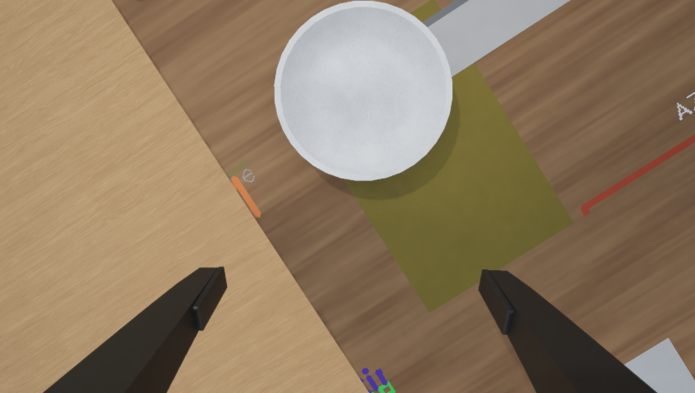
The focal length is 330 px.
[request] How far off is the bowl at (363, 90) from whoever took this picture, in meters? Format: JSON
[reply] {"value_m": 0.171}
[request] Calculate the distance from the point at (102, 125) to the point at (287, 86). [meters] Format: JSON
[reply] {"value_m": 1.122}
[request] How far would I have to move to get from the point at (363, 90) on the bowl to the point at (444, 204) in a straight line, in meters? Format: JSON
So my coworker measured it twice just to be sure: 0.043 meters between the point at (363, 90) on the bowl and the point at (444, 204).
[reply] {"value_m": 0.043}
